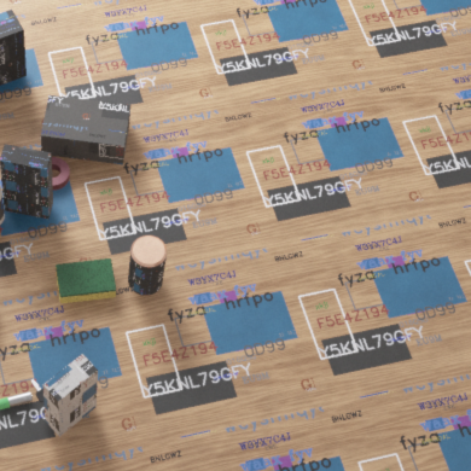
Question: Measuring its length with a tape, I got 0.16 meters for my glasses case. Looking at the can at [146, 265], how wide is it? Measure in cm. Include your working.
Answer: Distance from the camera ≈ 205.4 cm
Edges: (129, 263), (163, 267)
Apparent size = √((163 - 129)² + (267 - 263)²) = 34 px
Focal length ≈ 1130 px
True size = distance from the camera × apparent size / focal length = 205.4 × 34 / 1130 = 6.2 cm
